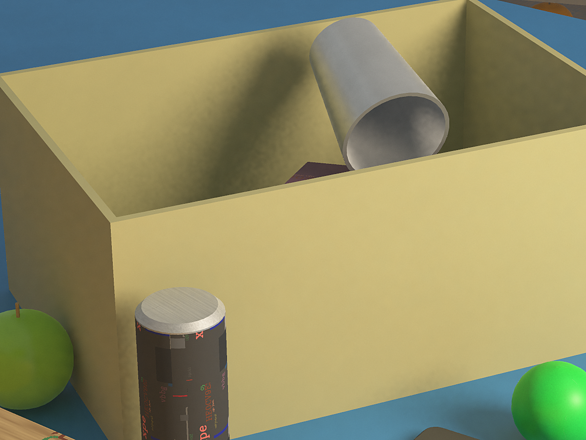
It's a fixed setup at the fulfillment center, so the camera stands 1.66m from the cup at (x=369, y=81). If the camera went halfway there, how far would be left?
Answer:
0.83m.
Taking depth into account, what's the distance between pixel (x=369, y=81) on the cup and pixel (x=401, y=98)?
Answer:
~0.09m.
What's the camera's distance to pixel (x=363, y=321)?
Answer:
~1.57m.
